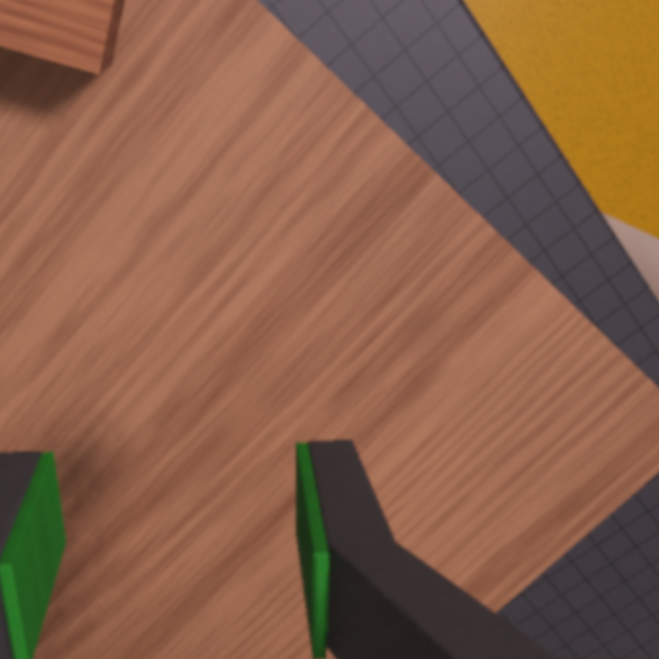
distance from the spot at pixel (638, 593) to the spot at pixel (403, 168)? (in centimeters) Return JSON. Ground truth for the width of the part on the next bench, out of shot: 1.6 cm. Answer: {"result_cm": 19.1}
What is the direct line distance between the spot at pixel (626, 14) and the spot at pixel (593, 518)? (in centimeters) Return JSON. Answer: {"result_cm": 105.7}
